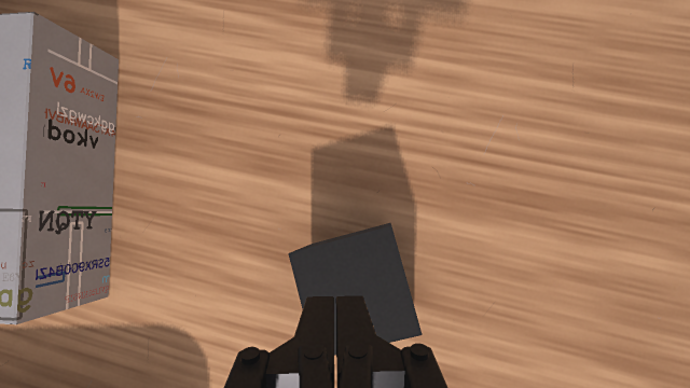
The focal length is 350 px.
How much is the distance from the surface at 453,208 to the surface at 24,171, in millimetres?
224 millimeters
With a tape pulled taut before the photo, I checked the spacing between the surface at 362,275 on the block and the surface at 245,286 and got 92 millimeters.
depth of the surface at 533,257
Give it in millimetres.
196 millimeters
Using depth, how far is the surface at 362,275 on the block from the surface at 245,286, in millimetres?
92 millimeters
